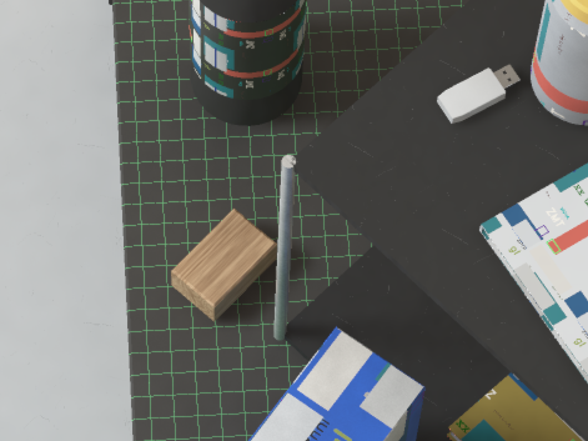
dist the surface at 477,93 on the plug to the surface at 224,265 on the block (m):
0.29
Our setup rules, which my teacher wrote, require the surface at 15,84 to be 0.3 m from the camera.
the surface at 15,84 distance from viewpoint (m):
2.68
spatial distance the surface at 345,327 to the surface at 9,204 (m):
0.78
